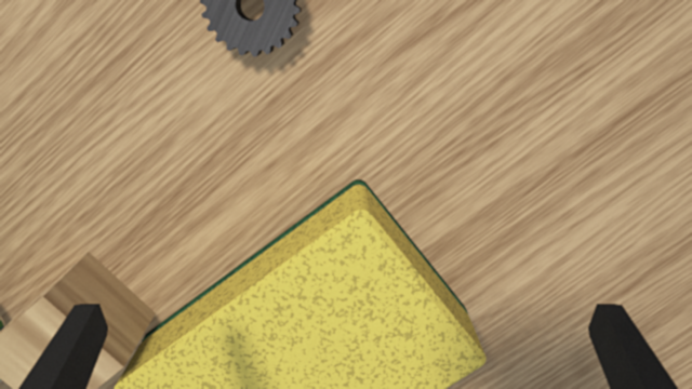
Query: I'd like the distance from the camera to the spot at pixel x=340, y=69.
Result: about 200 mm
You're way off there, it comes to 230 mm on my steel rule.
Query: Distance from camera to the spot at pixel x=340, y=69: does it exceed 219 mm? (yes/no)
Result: yes
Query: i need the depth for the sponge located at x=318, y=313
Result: about 219 mm
